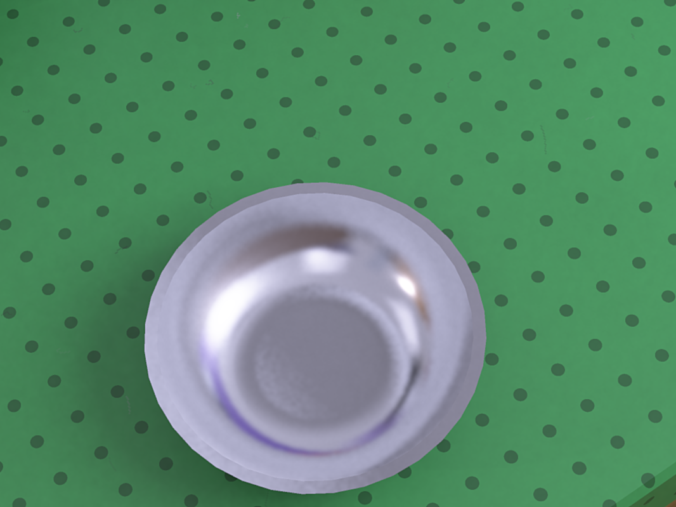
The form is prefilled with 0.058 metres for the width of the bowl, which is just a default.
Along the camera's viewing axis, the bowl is 0.412 metres out.
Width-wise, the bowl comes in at 0.08 metres.
